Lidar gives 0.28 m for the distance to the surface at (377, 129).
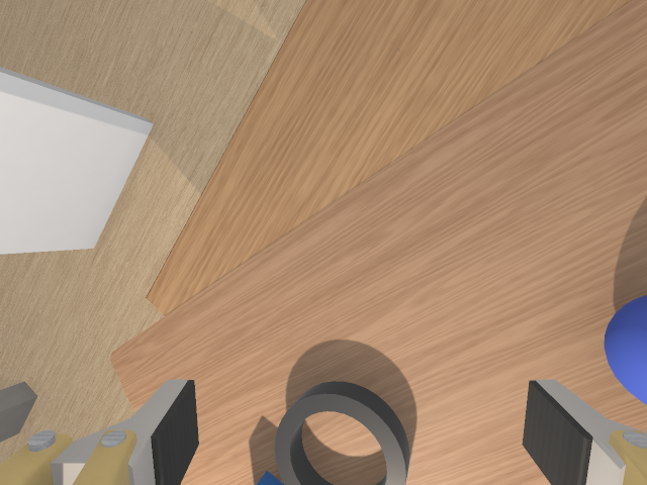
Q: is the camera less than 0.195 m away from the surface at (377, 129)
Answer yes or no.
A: no
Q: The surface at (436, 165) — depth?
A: 0.267 m
